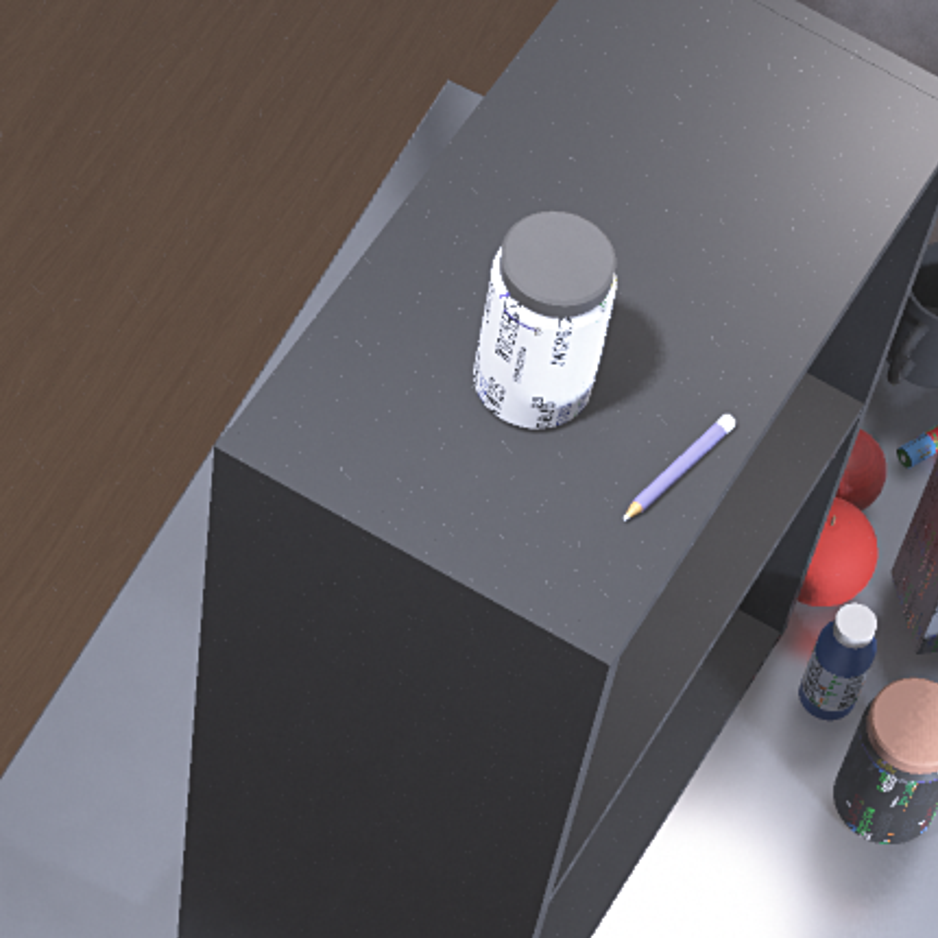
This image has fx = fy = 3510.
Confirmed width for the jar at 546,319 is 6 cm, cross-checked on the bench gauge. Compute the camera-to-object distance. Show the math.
Physical size ~ 6.0 cm, as given
Edge pixels: (485, 307), (604, 331)
Size in the image = sqrt((604 - 485)**2 + (331 - 307)**2) = 121 px
Distance = focal length * physical size / size in the image = 3510 * 6.0 / 121 = 174.0 cm
